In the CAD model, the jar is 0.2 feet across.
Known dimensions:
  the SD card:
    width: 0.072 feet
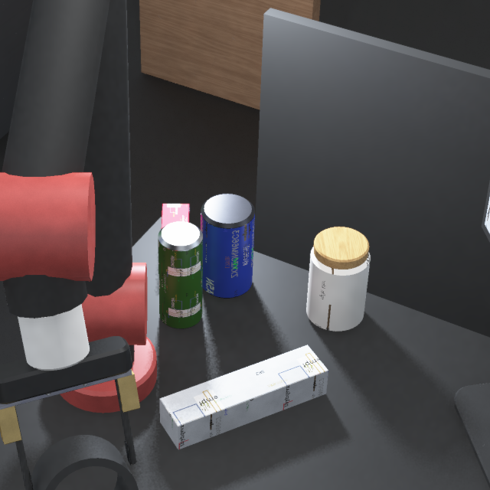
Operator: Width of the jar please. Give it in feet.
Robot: 0.2 feet
